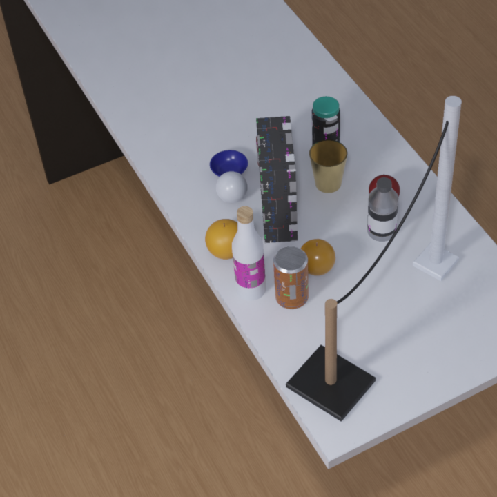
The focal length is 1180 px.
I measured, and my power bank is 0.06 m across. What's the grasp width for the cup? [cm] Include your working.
Distance from the camera ≈ 246.1 cm
Opposite edges: (311, 166), (344, 166)
Apparent size = 344 − 311 = 33 px
Real size = distance from the camera × apparent size / focal length = 246.1 × 33 / 1180 = 6.9 cm
